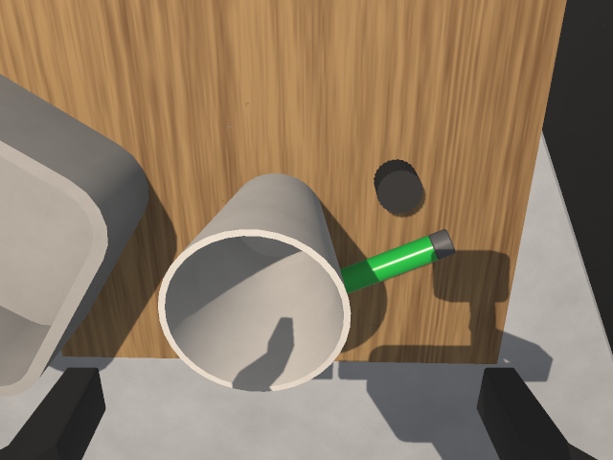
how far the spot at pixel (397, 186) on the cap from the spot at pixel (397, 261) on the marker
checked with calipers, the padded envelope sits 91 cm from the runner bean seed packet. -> approx. 5.3 cm
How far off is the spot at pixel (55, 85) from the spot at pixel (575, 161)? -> approx. 118.4 cm
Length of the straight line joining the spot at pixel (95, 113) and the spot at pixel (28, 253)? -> approx. 11.2 cm
